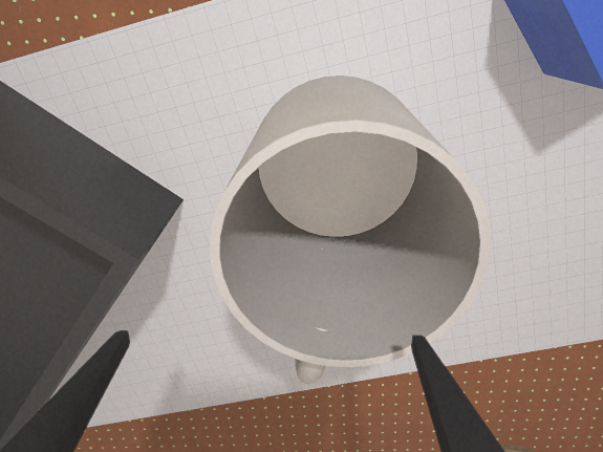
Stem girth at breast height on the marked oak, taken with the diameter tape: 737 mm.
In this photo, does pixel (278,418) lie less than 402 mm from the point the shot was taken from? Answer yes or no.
yes
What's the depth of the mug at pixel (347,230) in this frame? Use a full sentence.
The z-distance from the camera to the mug at pixel (347,230) is 233 mm.
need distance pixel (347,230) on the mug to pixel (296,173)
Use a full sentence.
In the real scene, pixel (347,230) on the mug and pixel (296,173) are separated by 41 mm, point to point.
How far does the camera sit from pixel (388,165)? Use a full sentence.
In camera coordinates, pixel (388,165) has a depth of 217 mm.
